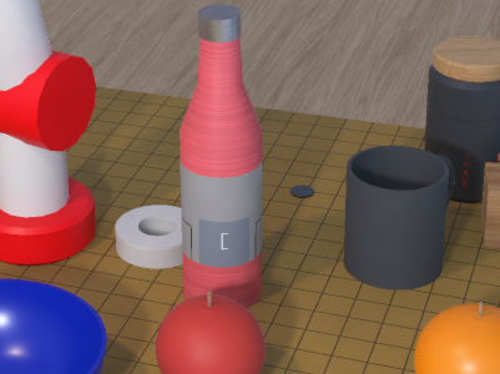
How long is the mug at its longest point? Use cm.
~11.4 cm
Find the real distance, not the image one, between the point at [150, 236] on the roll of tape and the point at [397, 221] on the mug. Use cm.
~19.8 cm
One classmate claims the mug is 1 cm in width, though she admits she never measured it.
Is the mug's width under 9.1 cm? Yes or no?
Yes
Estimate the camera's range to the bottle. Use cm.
~100.7 cm
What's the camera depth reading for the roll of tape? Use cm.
~112.6 cm
